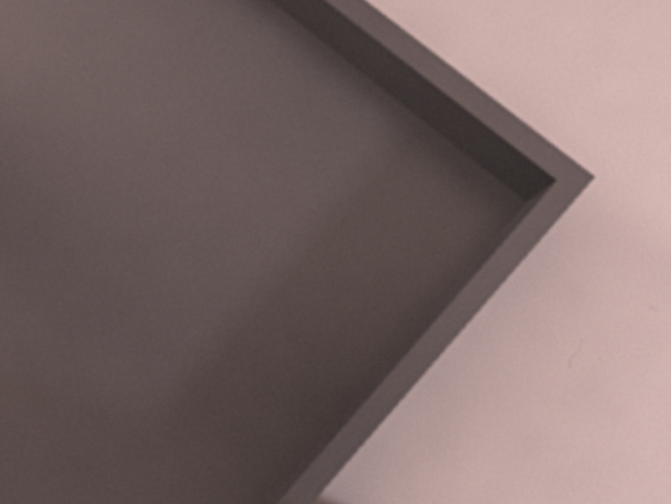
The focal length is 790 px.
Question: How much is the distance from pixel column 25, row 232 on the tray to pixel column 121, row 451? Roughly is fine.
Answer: 0.08 meters

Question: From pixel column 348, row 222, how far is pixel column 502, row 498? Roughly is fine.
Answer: 0.09 meters

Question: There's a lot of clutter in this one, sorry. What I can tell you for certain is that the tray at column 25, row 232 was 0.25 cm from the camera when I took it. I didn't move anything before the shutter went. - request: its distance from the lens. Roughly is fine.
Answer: About 0.25 meters, going by the photo. Is 0.25 cm a typo?

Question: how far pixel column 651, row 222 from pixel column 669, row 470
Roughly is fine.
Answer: 0.07 meters

